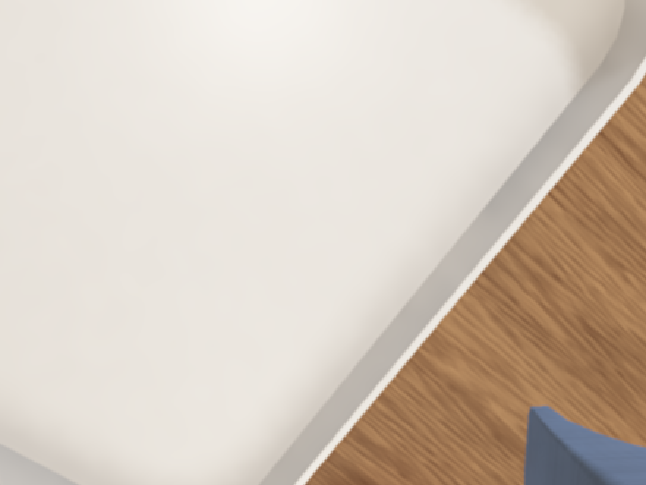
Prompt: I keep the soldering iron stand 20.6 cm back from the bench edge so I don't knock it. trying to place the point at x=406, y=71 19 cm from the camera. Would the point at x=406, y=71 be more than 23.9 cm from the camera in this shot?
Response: yes

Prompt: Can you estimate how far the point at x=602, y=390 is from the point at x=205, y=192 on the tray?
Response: approx. 19.4 cm

